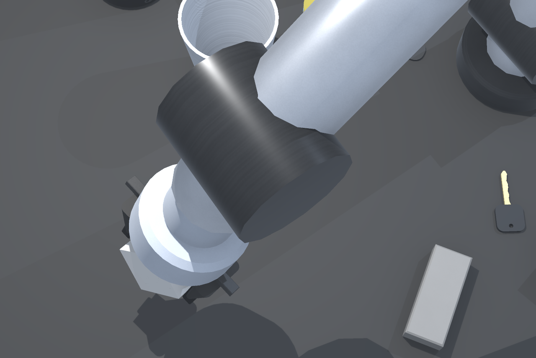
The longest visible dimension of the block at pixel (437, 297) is 87mm.
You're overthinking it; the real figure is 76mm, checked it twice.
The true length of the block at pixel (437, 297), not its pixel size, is 76mm.
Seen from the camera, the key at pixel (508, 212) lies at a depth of 738mm.
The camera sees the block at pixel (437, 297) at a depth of 699mm.
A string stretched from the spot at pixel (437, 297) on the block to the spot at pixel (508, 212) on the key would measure 99mm.
